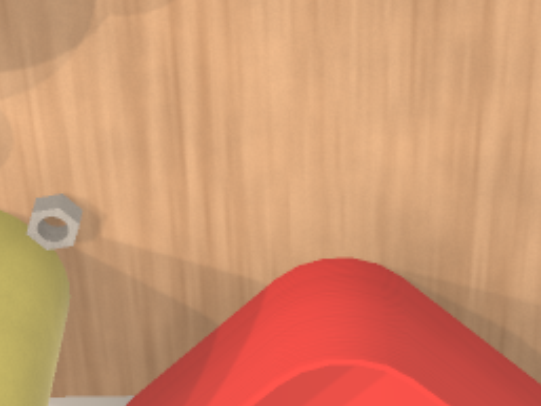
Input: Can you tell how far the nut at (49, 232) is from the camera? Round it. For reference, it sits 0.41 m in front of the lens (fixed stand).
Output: 0.41 m
